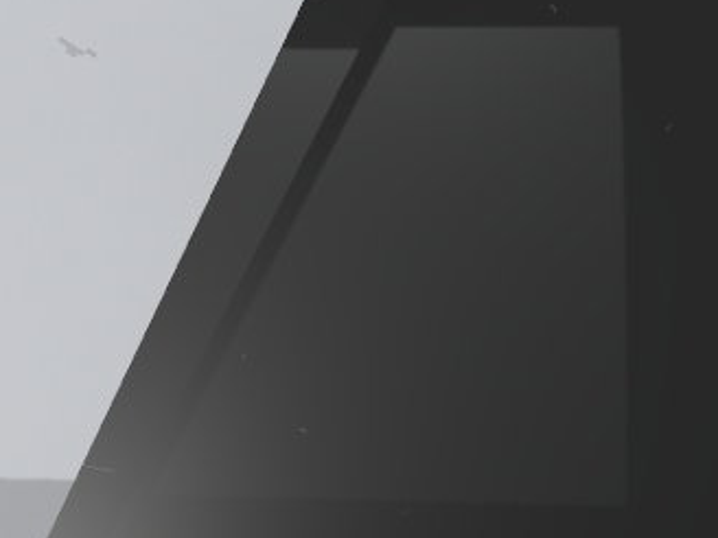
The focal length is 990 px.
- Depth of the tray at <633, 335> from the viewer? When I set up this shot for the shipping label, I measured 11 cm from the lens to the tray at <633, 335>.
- Depth: 11 cm.
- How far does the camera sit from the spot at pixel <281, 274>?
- 11.1 cm from the camera.
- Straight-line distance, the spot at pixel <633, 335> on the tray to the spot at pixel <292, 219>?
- 4 cm
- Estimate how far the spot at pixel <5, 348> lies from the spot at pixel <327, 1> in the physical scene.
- I get 6.6 cm.
